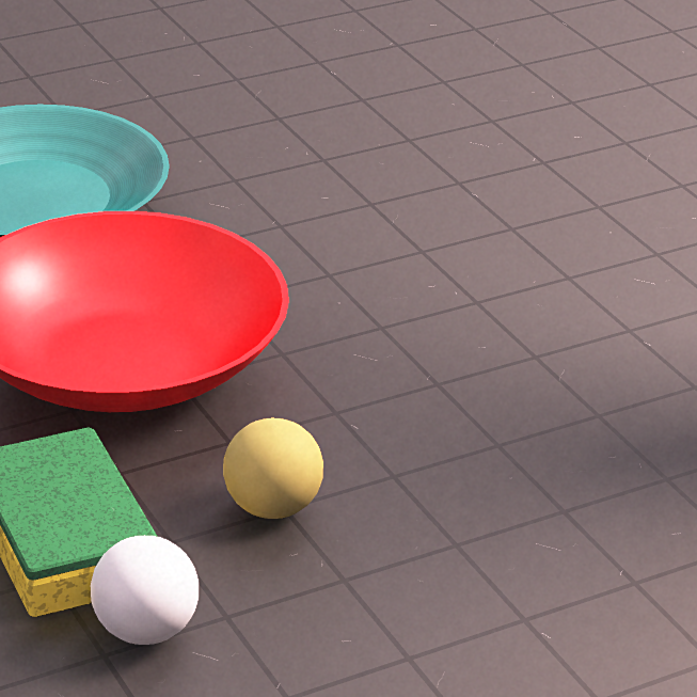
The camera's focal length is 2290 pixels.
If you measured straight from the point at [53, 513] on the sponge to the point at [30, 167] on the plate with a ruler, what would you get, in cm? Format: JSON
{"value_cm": 33.6}

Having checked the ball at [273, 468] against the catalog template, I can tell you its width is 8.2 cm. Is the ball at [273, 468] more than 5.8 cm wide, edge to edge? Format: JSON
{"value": true}

